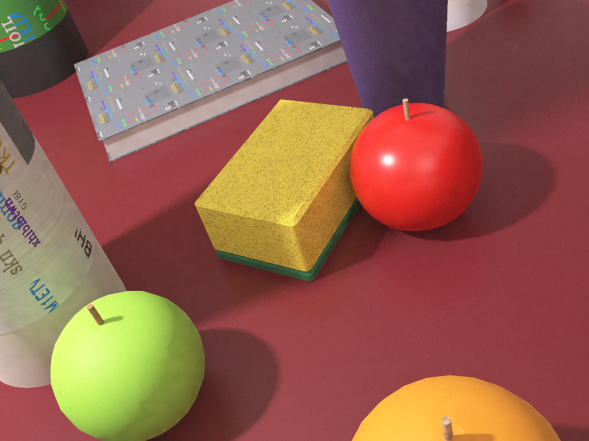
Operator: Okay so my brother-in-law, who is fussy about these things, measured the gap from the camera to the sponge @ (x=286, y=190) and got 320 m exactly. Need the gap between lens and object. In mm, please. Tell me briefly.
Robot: About 318 mm, going by the photo. Is 320 m a typo?
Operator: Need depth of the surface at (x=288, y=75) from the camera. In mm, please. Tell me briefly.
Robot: The surface at (x=288, y=75) sits about 459 mm away.
